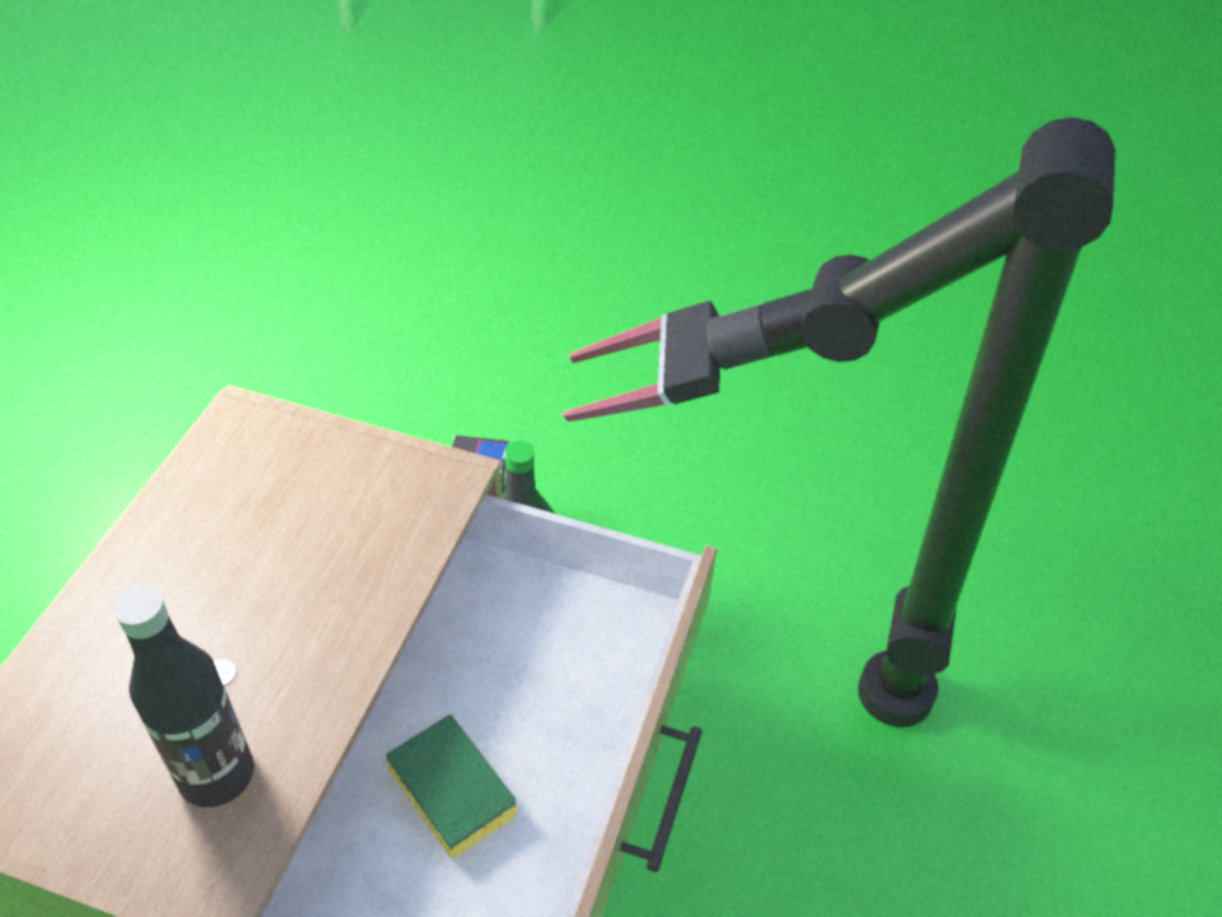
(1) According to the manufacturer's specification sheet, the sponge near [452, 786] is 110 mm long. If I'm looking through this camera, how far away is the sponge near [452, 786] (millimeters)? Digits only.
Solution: 1025
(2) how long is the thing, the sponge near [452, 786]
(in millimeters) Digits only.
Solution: 110
